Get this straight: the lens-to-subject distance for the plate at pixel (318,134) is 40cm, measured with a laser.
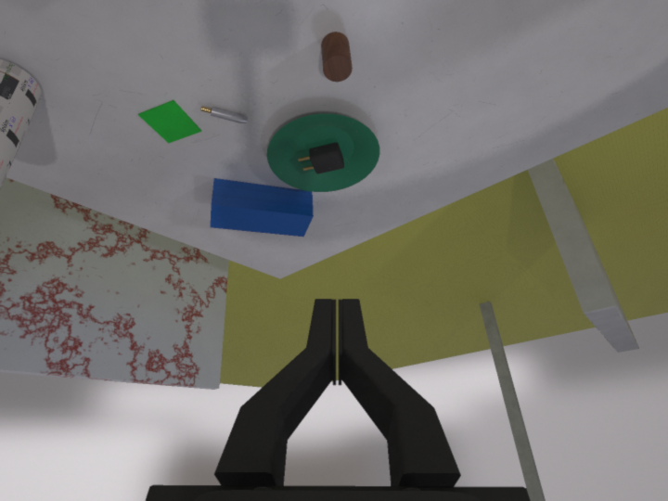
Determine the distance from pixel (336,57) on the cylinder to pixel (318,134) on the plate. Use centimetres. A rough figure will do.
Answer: about 11cm
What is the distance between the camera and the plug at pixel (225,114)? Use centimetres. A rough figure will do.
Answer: about 36cm
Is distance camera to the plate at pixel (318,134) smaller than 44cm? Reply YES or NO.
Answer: YES
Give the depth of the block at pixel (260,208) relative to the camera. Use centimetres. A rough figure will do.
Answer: about 45cm
